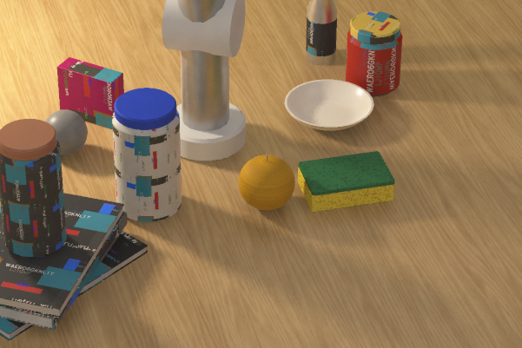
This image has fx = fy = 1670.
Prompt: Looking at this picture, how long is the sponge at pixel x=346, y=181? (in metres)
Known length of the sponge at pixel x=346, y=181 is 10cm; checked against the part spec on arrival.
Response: It's 0.1 m long.

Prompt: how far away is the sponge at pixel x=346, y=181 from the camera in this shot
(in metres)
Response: 1.82 m.

